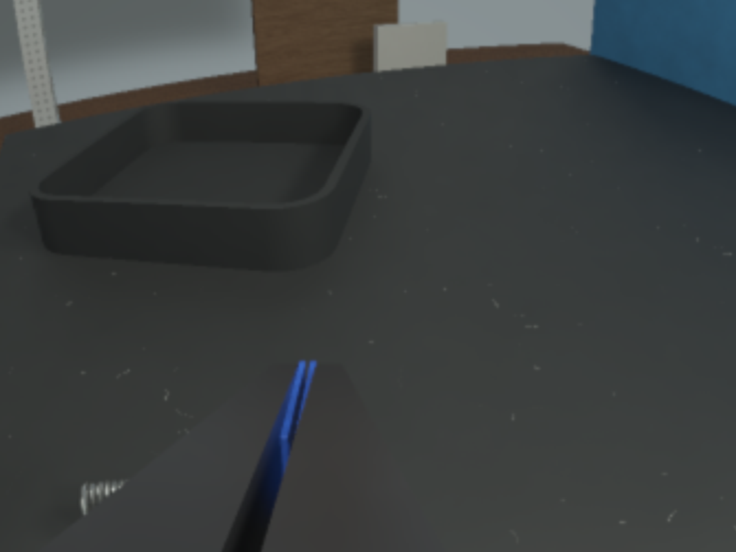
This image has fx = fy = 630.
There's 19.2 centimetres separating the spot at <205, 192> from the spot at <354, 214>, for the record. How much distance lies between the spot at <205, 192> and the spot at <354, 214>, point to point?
19.2 centimetres
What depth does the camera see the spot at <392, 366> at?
That's 47.5 centimetres.
